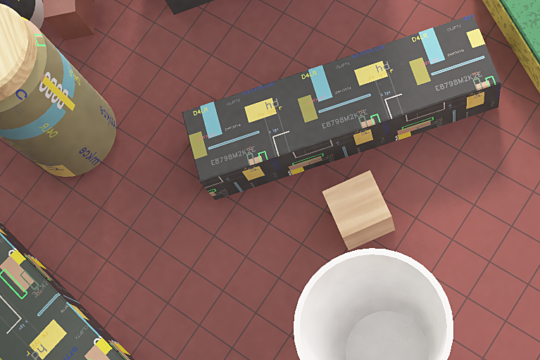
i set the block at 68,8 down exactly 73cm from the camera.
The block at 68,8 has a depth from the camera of 73cm.
